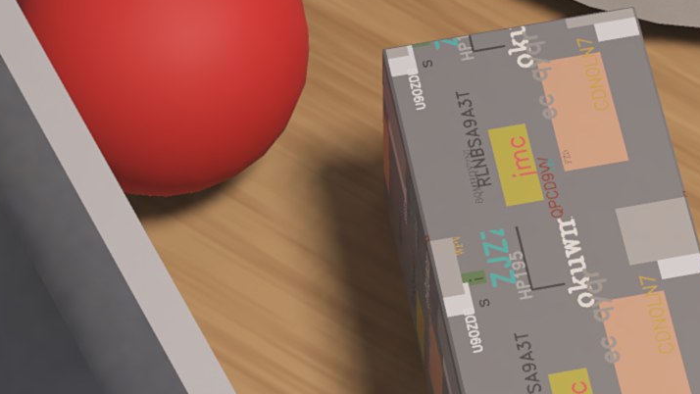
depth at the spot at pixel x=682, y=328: 85.8 cm
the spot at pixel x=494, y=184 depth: 87.9 cm
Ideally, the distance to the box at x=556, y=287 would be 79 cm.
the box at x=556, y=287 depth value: 86.4 cm
